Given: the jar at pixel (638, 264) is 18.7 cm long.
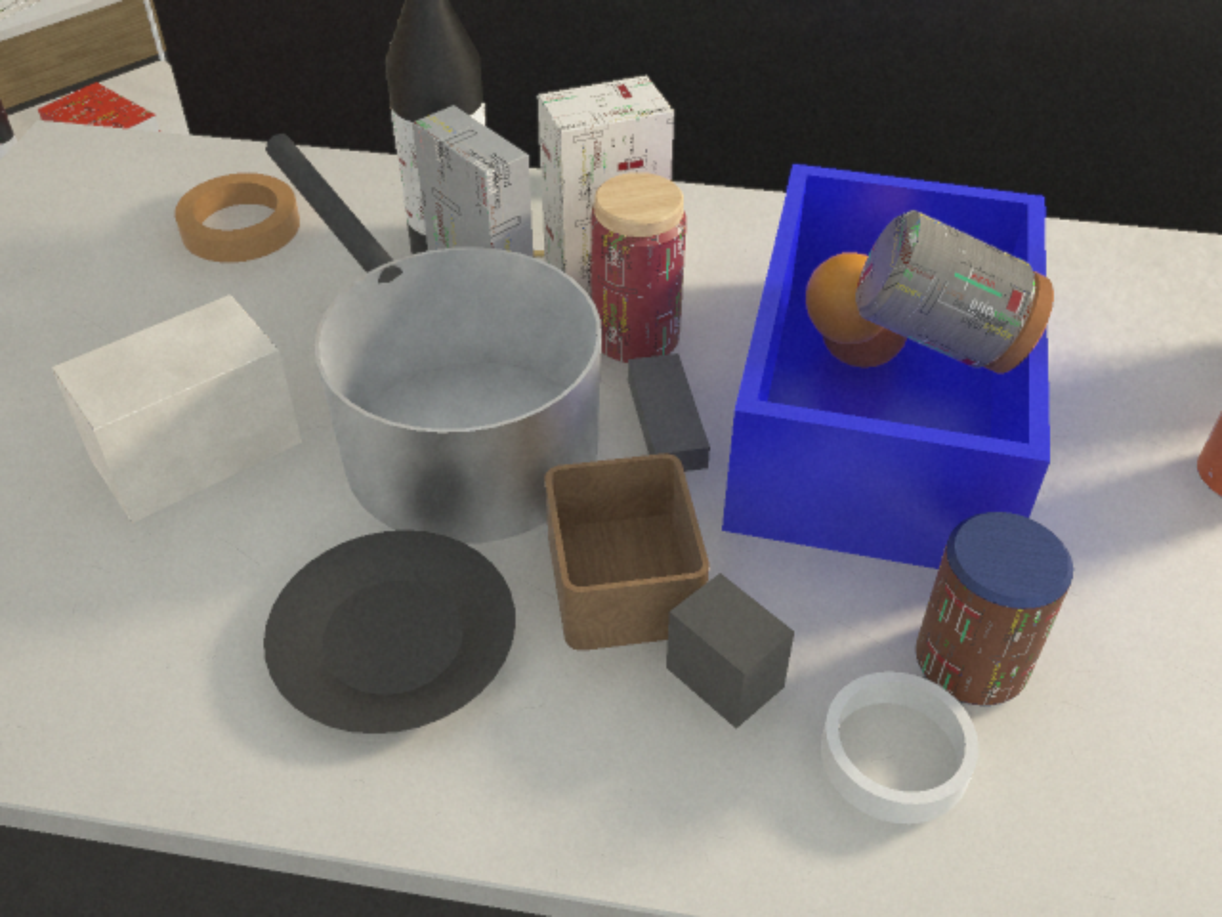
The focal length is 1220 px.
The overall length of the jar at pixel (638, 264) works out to 18.7 cm.
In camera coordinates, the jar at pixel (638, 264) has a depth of 118.5 cm.
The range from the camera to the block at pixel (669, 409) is 119.6 cm.
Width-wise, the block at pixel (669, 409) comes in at 5.9 cm.
